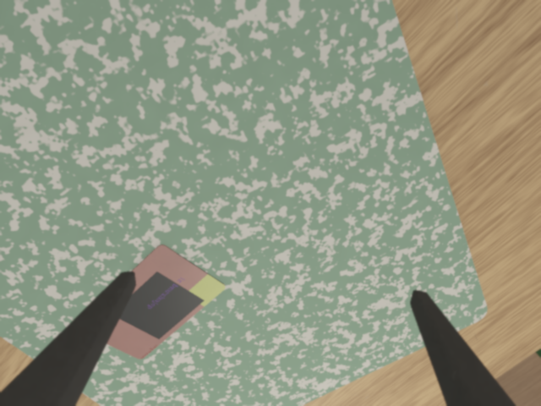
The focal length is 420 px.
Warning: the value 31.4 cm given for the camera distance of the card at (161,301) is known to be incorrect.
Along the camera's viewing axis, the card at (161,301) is 27 cm out.
